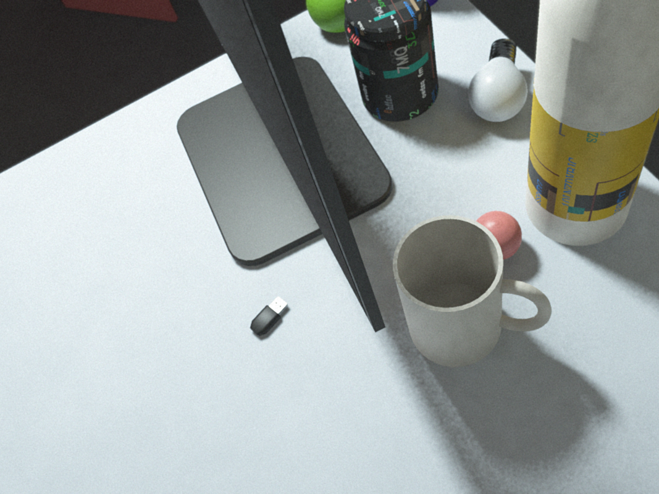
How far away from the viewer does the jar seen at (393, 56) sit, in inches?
~23.8 in
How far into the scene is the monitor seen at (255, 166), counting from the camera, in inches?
~27 in
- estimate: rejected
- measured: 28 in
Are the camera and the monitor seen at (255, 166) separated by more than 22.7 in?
yes
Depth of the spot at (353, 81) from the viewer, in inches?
~29.7 in
